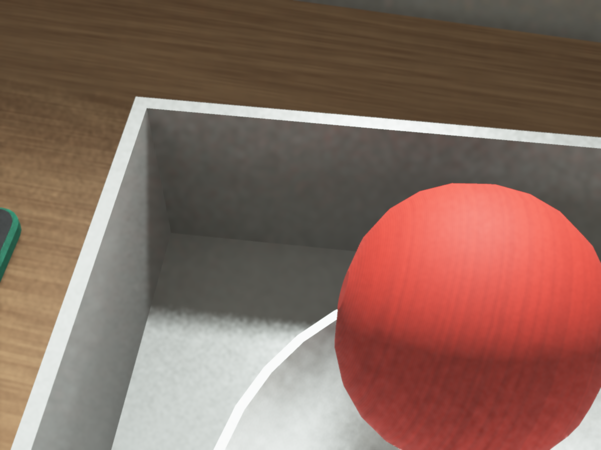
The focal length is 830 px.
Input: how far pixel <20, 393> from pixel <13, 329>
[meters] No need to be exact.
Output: 0.03 metres
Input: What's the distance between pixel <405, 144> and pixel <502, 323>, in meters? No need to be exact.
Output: 0.11 metres
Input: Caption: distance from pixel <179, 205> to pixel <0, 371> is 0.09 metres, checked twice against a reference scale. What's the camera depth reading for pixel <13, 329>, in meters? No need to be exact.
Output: 0.31 metres
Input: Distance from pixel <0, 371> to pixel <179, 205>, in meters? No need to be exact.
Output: 0.09 metres
